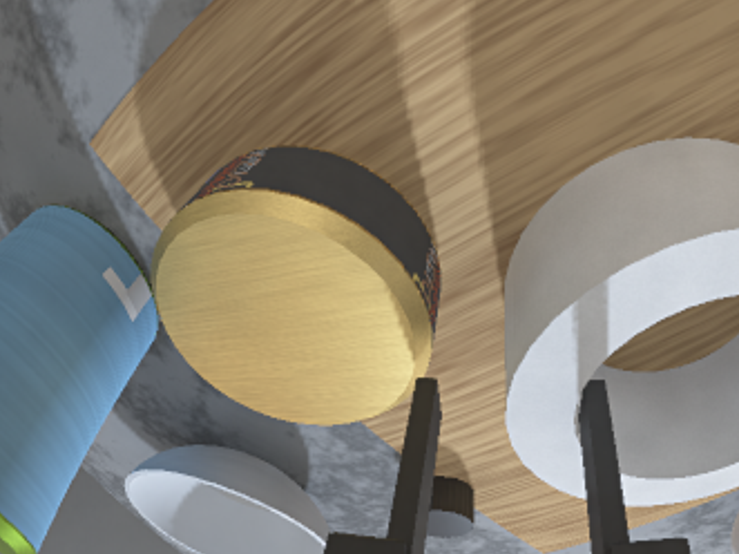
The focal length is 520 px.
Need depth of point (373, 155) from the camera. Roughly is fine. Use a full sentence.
The distance from the camera to point (373, 155) is 14 centimeters.
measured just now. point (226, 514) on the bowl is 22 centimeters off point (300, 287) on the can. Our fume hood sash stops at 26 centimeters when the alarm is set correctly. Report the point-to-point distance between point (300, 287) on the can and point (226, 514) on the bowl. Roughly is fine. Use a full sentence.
The segment joining point (300, 287) on the can and point (226, 514) on the bowl has a length of 22 centimeters.
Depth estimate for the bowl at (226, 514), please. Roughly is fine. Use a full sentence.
The camera depth at the bowl at (226, 514) is 28 centimeters.
